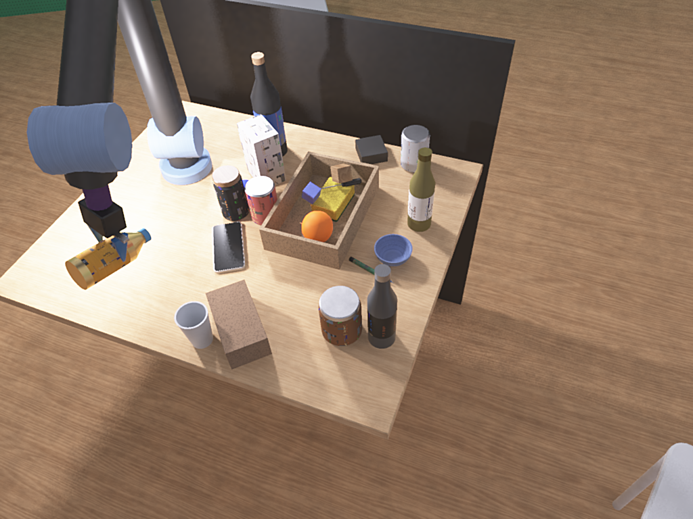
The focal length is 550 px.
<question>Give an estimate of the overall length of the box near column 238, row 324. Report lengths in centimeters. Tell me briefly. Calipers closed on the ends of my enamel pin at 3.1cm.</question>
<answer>Along its longest axis, the box near column 238, row 324 measures 17.9 cm.</answer>
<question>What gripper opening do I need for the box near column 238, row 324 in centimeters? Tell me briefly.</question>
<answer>The box near column 238, row 324 measures 8.8 cm across.</answer>
